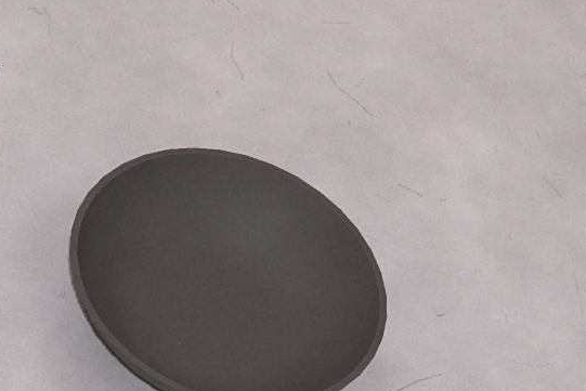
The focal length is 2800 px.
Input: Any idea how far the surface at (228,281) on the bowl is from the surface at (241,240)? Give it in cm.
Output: Approximately 1.9 cm
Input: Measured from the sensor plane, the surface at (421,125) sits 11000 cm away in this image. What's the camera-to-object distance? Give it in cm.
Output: I think there's been a mix-up: it looks like 121 cm, not 11000 cm.
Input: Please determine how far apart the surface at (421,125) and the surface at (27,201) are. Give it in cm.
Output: Approximately 19.1 cm
